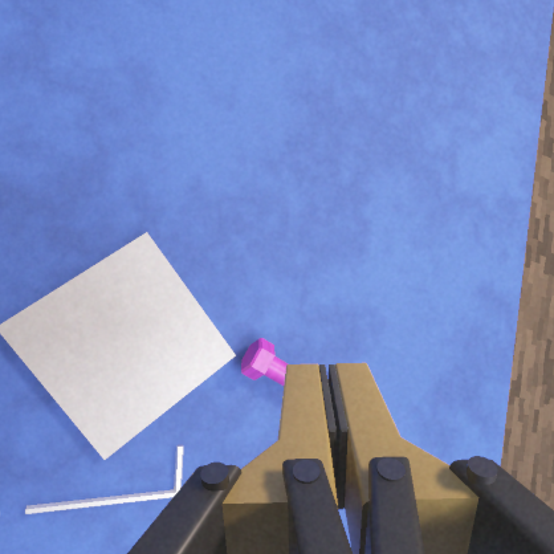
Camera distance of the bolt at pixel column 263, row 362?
8.9 inches
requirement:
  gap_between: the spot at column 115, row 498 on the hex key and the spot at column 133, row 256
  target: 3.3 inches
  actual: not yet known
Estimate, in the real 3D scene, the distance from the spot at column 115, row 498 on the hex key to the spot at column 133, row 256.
4.7 inches
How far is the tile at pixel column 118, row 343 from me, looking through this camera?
8.5 inches
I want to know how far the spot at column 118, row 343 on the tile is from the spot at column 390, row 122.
8.4 inches
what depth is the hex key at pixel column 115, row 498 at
8.5 inches
